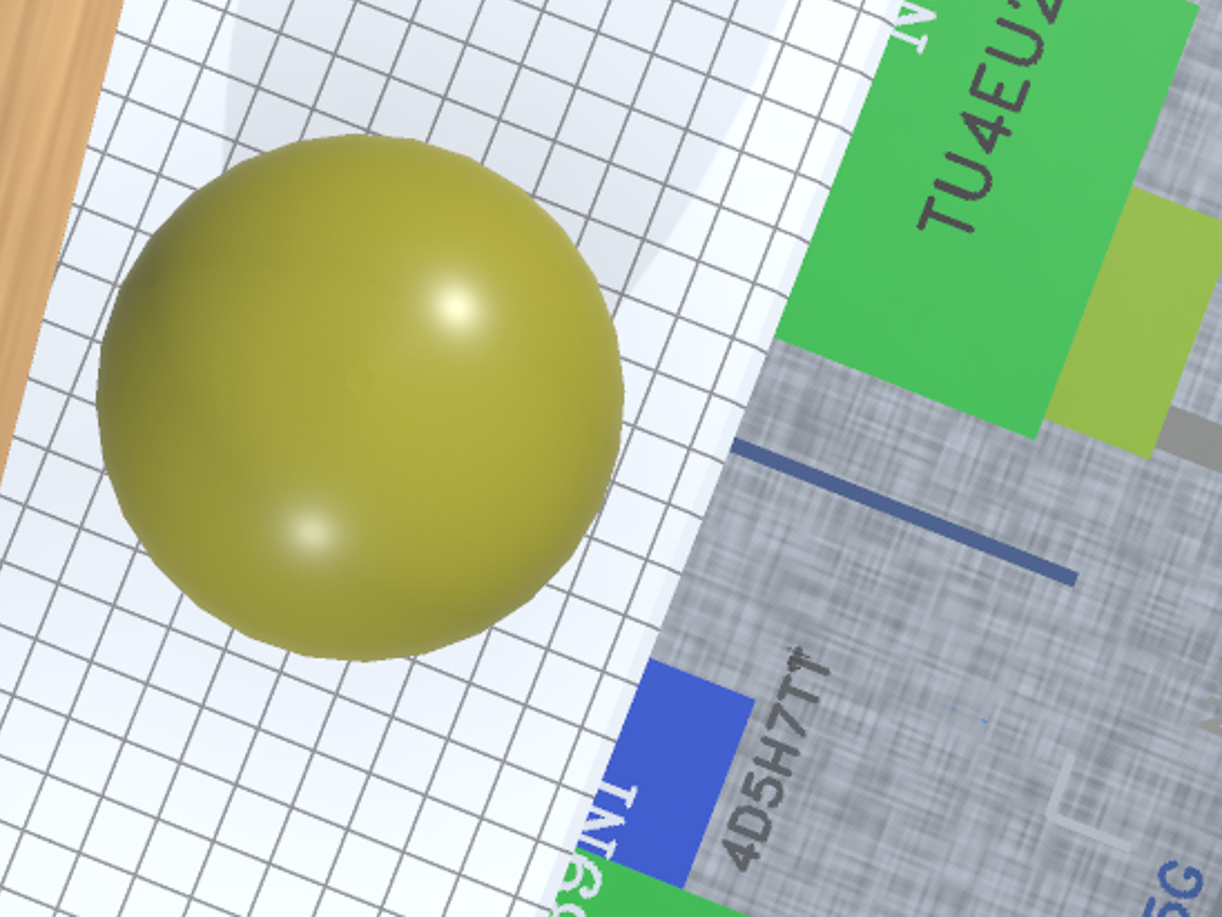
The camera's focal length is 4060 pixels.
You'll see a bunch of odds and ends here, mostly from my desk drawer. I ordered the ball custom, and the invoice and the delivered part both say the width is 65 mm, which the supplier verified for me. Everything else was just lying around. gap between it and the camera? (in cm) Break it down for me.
Real size ≈ 6.5 cm (given)
Opposite edges: (110, 314), (609, 481)
Apparent size = √((609 − 110)² + (481 − 314)²) = 526 px
Distance = focal length × real size / apparent size = 4060 × 6.5 / 526 = 50.2 cm
